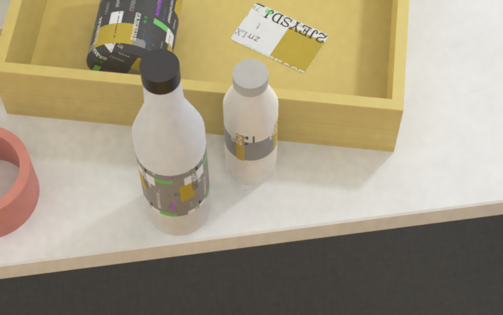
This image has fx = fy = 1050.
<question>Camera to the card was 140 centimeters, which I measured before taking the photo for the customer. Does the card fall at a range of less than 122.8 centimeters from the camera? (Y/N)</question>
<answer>N</answer>
